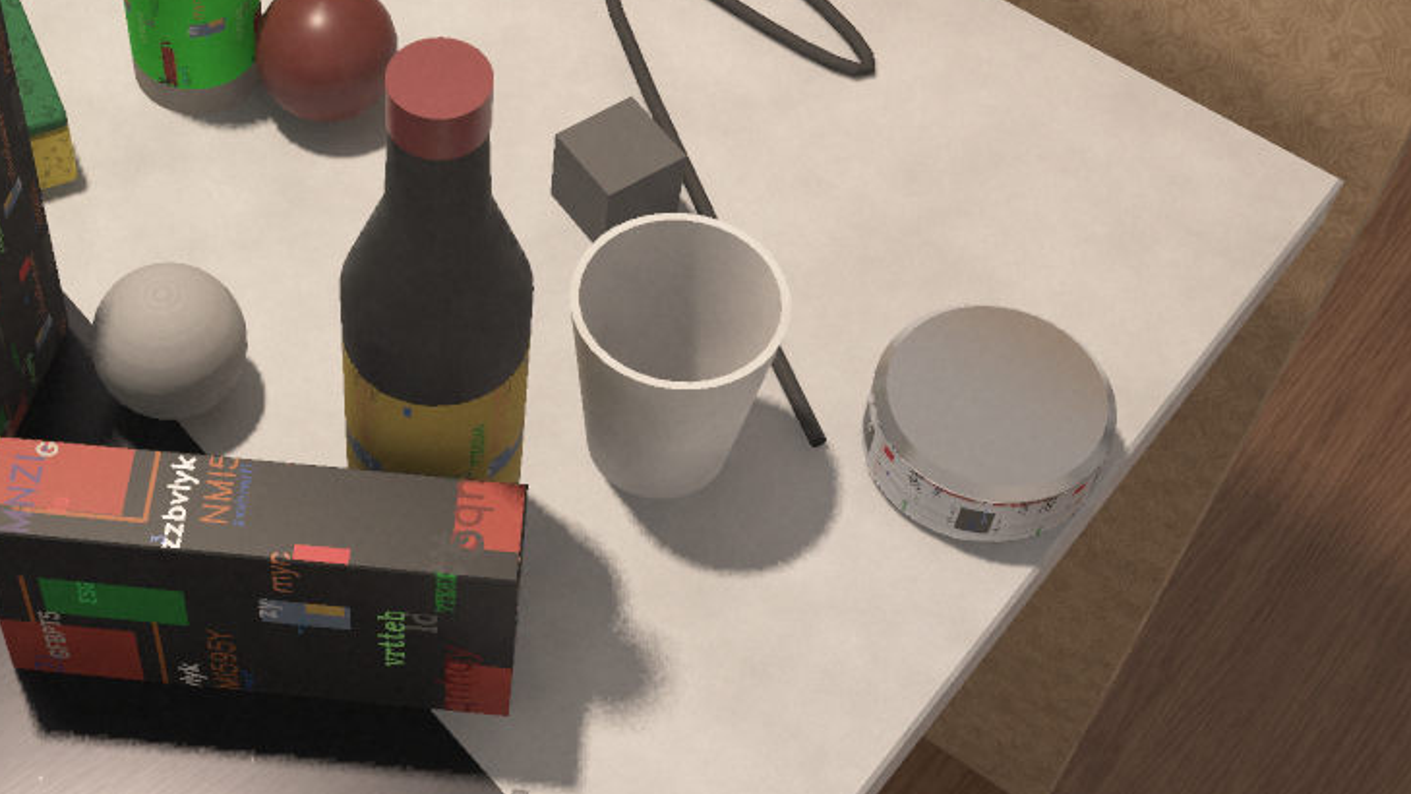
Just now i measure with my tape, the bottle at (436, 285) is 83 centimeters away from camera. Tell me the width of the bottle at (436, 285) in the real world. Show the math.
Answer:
Depth ~ 83.0 cm, as given
Opposite edges: (350, 251), (530, 263)
Apparent size = sqrt((530 - 350)**2 + (263 - 251)**2) = 180 px
Focal length ~ 2320 px
True size = depth * apparent size / focal length = 83.0 * 180 / 2320 = 6.4 cm
